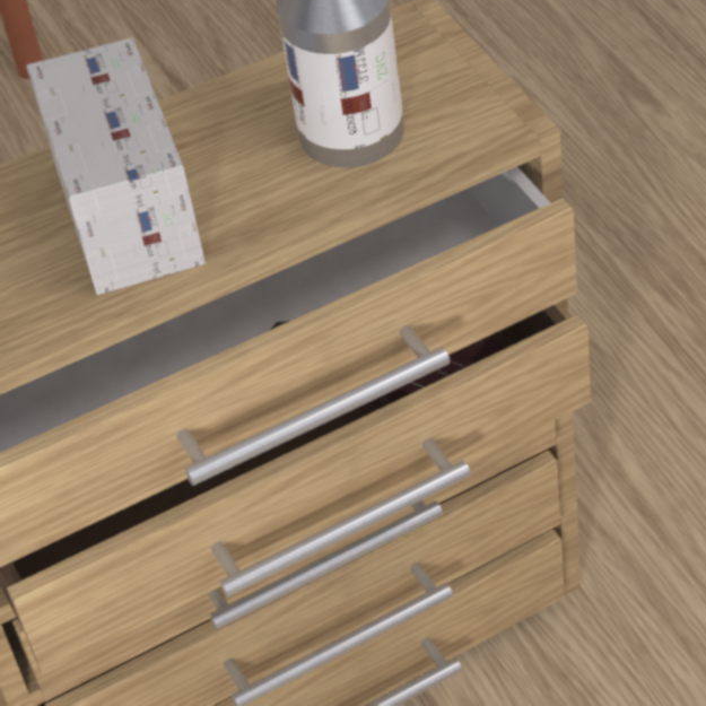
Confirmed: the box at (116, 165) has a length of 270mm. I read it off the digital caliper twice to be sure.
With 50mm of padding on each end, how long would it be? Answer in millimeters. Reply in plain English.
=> It works out to 370mm.
